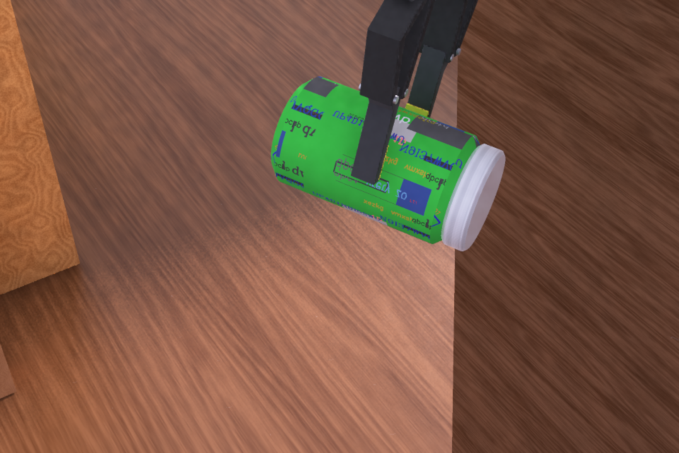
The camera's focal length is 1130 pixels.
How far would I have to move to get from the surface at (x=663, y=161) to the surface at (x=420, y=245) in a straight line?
1.25 metres

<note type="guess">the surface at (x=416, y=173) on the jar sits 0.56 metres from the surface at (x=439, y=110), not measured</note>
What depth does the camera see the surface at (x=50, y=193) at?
1.91 metres

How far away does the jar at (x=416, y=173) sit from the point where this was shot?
0.64 metres

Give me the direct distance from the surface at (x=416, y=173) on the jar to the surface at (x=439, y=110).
1.73 metres

